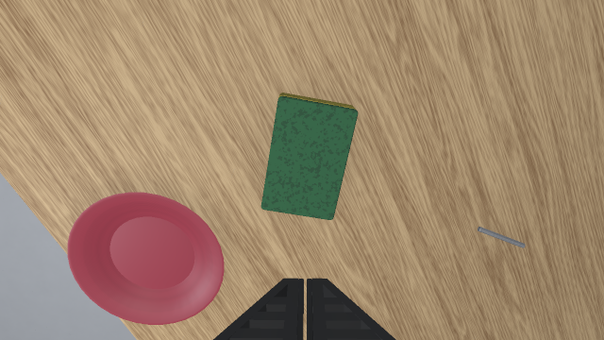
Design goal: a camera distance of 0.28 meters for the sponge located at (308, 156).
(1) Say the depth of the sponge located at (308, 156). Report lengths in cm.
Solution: 34.3 centimeters
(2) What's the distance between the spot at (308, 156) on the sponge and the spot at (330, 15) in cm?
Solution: 12.8 centimeters
